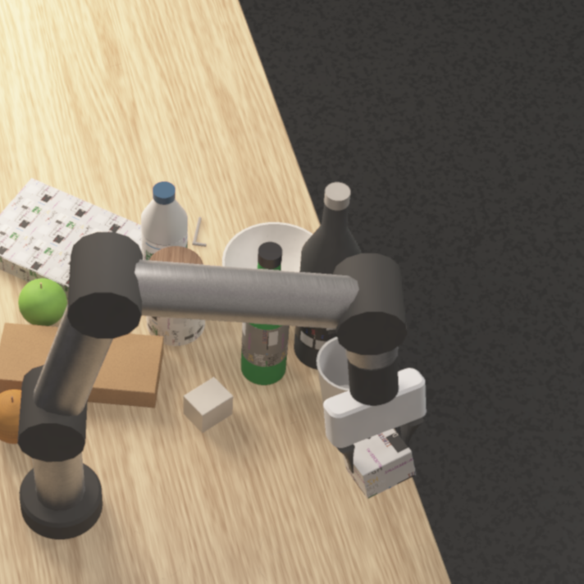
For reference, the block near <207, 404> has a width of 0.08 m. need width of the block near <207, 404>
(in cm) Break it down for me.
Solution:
Physical size = 8.0 cm, as given
Answer: 8.0 cm
